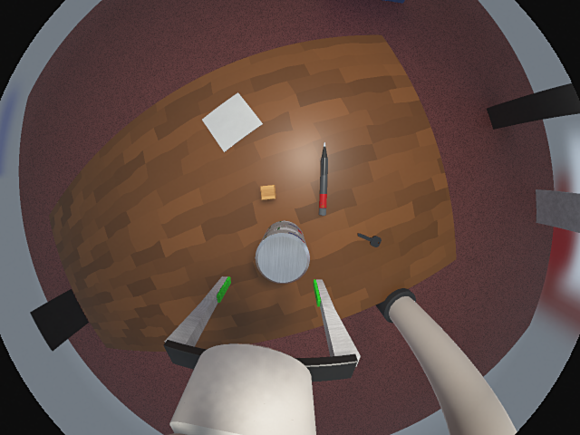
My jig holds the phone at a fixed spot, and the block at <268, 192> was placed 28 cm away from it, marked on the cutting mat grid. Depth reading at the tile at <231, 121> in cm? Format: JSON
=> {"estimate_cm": 28.2}
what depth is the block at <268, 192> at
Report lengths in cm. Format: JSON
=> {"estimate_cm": 28}
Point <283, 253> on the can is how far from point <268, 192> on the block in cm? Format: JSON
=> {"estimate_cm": 10.2}
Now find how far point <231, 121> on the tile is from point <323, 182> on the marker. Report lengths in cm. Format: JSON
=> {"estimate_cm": 18}
